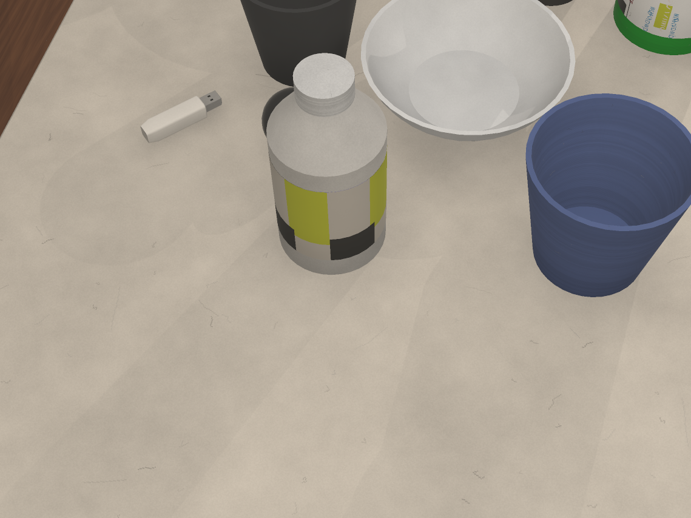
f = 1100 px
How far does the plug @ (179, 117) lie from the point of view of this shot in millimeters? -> 675 millimeters, roughly.
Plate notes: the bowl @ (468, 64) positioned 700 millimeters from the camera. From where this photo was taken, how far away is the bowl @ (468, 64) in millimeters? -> It's 700 millimeters away.
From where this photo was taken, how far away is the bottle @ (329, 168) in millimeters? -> 543 millimeters from the camera.
